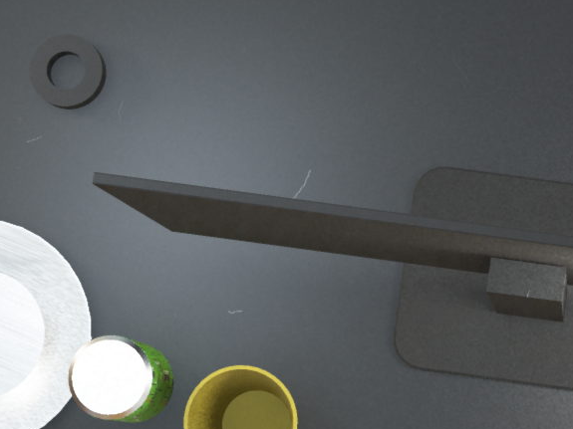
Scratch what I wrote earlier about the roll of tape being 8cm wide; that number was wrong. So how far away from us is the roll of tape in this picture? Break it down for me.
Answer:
Physical size ≈ 6.3 cm
Endpoints: (40, 45), (94, 98)
Apparent size = √((94 − 40)² + (98 − 45)²) = 76 px
Focal length ≈ 2730 px
Distance from the camera = focal length × physical size ÷ apparent size = 2730 × 6.3 ÷ 76 = 226.3 cm
